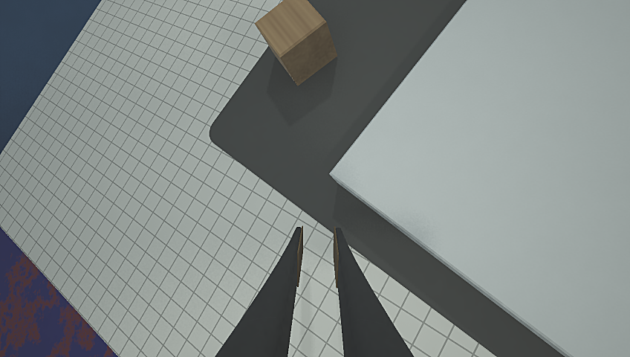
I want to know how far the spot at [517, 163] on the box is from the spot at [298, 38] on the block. It comes to 0.116 m.
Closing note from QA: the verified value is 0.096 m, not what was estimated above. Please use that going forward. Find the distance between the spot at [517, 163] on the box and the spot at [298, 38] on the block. Using the given value, 0.096 m.
